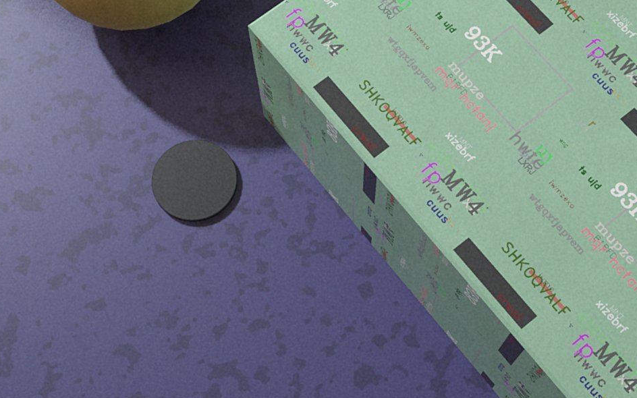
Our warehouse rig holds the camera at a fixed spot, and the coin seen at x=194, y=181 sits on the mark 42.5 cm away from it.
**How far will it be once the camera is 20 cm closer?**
That comes to 22.5 cm.

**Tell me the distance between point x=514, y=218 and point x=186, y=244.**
14.1 cm

